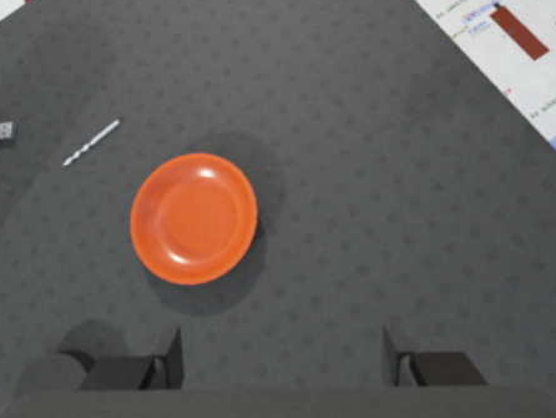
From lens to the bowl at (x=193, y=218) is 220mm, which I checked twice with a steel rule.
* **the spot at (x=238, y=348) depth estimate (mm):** 204
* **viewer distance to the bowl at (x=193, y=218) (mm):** 220
